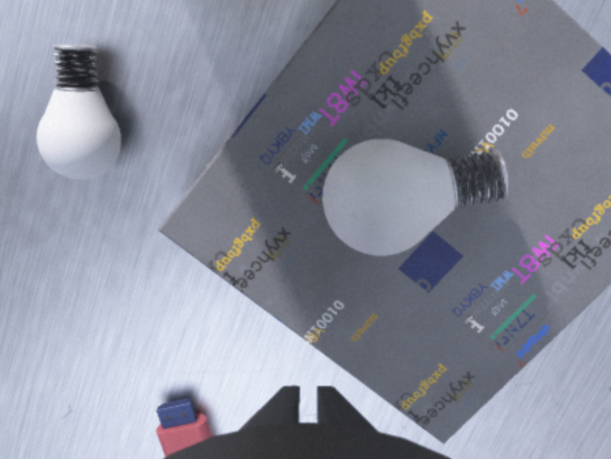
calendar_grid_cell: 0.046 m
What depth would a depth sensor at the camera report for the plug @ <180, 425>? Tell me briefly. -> That's 0.252 m.
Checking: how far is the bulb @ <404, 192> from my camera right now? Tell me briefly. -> The camera is 0.155 m from the bulb @ <404, 192>.
